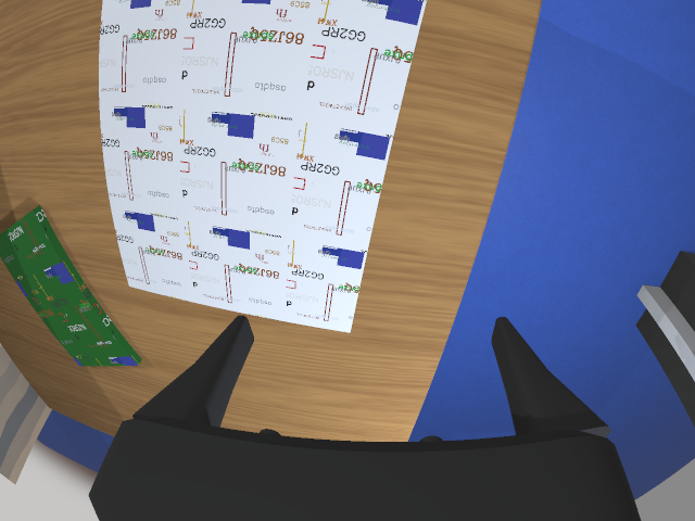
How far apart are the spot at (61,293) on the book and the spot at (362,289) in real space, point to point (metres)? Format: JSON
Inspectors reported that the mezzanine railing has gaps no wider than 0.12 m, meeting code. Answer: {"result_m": 0.327}
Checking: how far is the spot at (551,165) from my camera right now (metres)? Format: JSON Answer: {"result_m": 0.801}
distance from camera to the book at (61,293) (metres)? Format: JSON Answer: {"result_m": 0.296}
